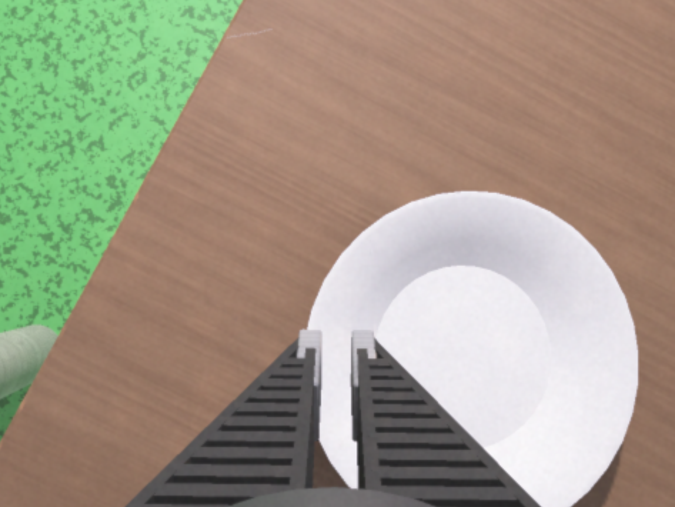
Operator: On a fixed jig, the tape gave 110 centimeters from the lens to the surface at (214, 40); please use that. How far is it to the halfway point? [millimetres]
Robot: 550 mm.
